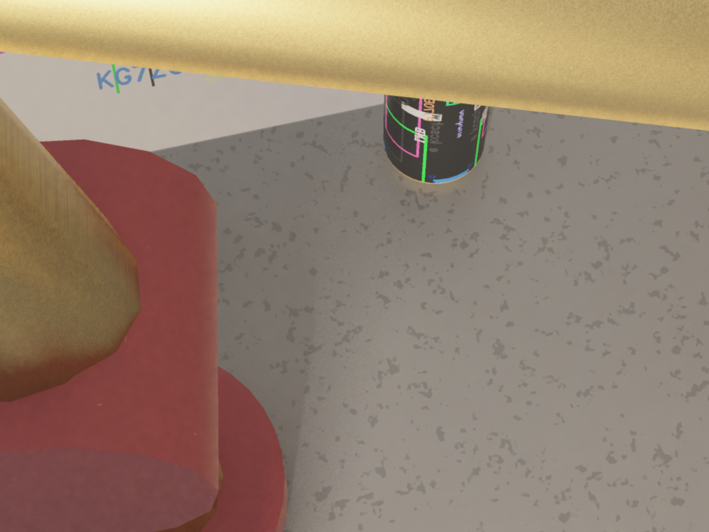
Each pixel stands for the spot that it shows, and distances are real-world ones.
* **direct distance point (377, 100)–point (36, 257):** 49.3 inches.
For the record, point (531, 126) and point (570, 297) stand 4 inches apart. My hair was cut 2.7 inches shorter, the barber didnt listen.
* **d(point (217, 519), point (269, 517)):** 0.9 inches.
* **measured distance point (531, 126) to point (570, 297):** 4 inches.
